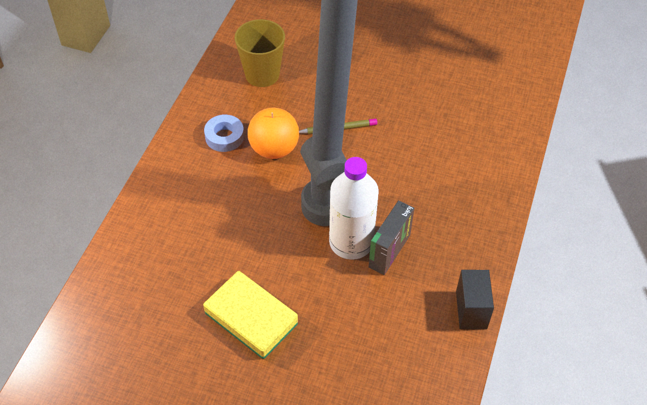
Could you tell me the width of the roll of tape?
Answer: 0.2 feet.
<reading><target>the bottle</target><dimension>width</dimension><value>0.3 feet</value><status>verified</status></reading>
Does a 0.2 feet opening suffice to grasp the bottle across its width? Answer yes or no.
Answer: No.
